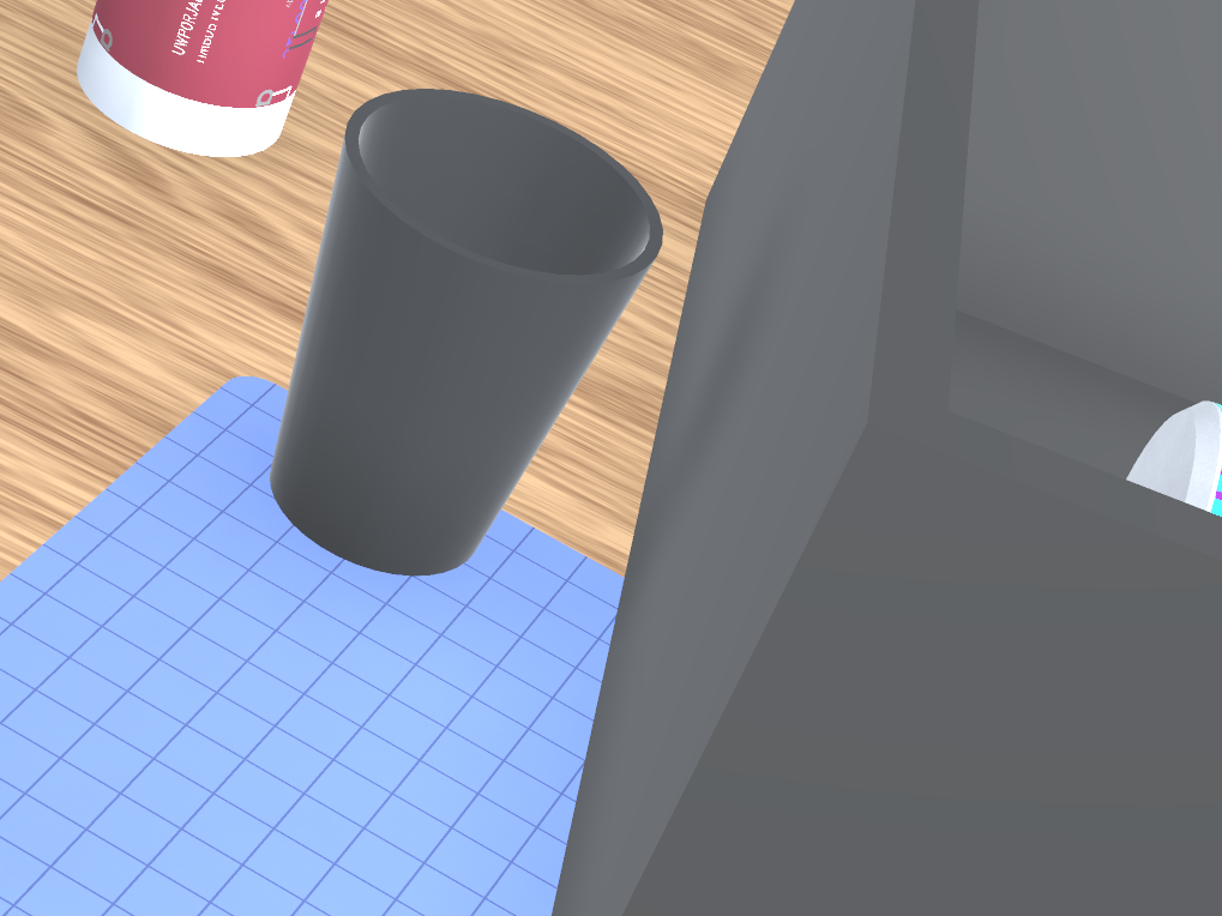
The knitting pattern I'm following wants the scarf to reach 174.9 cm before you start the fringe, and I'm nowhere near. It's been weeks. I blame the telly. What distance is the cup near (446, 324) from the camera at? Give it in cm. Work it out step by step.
Actual size: about 6.1 cm
Opposite edges: (307, 306), (586, 368)
Apparent size = sqrt((586 - 307)^2 + (368 - 306)^2) = 286 px
Focal length: about 3390 px
Distance = focal length * actual size / apparent size = 3390 * 6.1 / 286 = 72.3 cm
